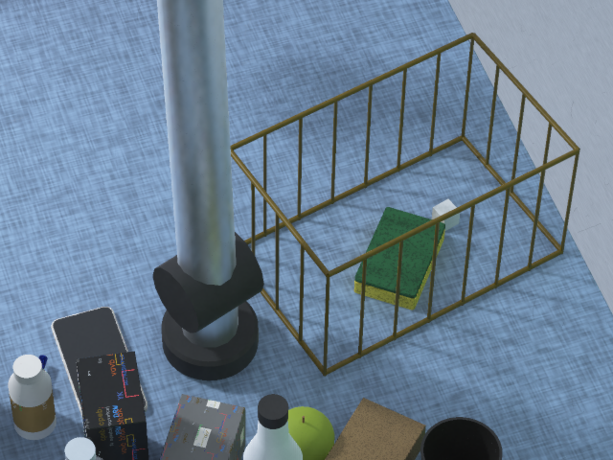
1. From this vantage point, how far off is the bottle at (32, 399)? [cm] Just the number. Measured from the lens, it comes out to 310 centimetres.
310
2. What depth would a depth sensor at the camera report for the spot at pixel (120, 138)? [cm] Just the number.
350
